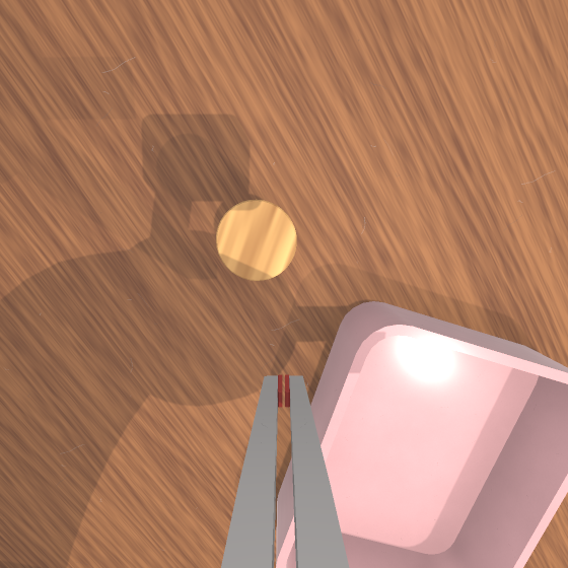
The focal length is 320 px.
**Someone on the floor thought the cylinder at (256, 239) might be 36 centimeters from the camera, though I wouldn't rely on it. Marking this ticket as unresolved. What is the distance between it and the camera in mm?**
136mm

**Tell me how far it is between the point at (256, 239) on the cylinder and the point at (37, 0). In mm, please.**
181mm

